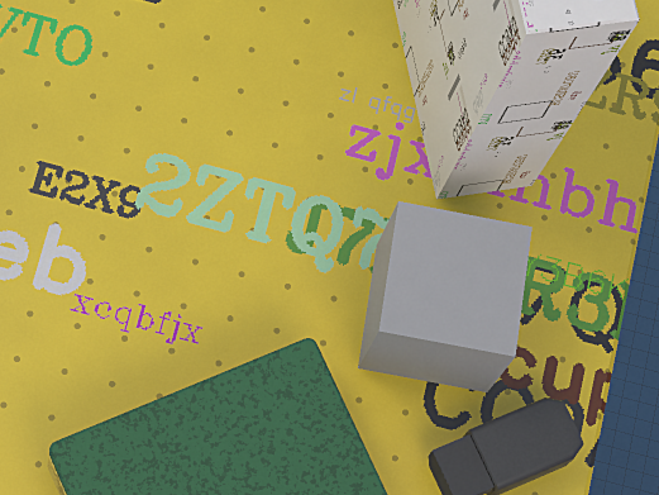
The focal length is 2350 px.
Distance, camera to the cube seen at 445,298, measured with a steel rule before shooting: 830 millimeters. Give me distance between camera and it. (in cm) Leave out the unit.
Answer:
83
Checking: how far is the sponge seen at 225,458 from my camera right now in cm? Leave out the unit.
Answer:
82.4
